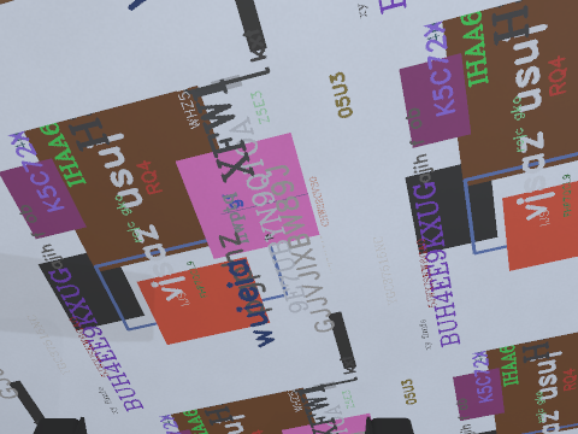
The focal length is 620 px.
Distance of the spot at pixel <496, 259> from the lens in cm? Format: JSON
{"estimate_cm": 17}
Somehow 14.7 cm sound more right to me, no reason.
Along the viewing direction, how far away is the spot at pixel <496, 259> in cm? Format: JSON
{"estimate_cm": 17}
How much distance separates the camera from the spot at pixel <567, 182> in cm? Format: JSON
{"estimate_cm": 15.8}
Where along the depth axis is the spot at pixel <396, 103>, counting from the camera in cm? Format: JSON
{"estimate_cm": 14.7}
